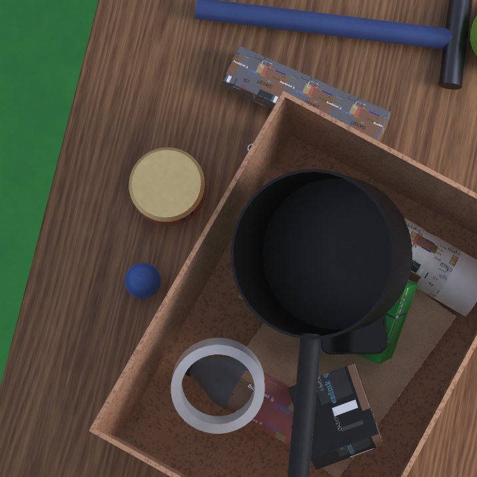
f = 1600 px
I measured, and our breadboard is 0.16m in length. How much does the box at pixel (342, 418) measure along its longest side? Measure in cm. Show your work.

Depth: about 163.9 cm
Edge pixels: (320, 375), (349, 457)
Span in pixels = sqrt((349 - 320)^2 + (457 - 375)^2) = 87 px
Real span = depth * span in pixels / focal length = 163.9 * 87 / 1600 = 8.9 cm
